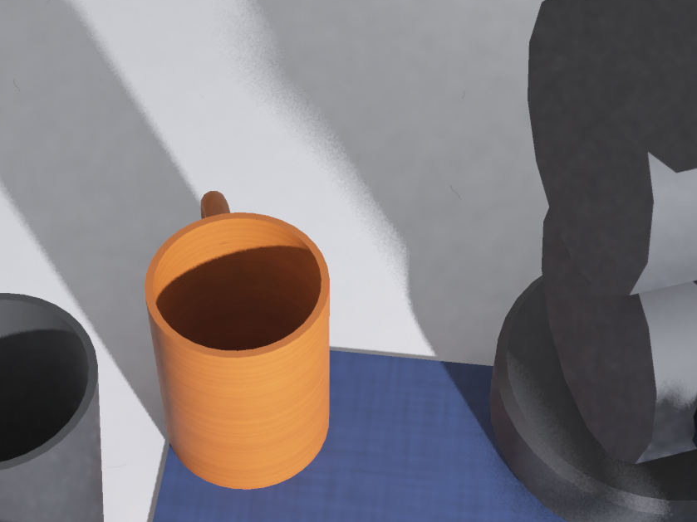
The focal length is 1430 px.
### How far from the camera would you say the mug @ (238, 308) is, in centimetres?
57.7 cm

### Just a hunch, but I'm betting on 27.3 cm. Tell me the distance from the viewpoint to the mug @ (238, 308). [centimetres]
57.7 cm

